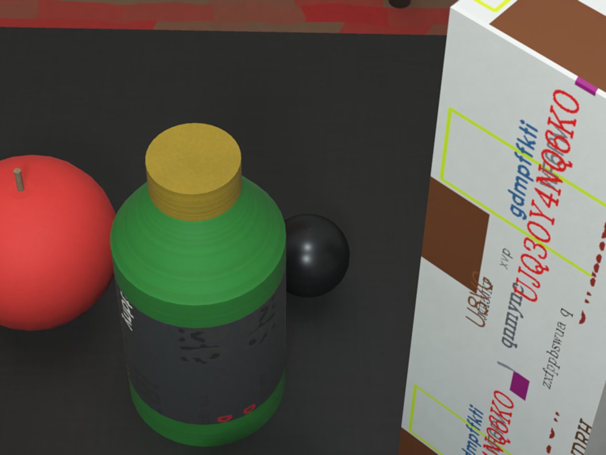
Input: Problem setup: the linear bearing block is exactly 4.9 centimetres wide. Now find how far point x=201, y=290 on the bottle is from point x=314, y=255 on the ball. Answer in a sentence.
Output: It's about 9.6 centimetres.
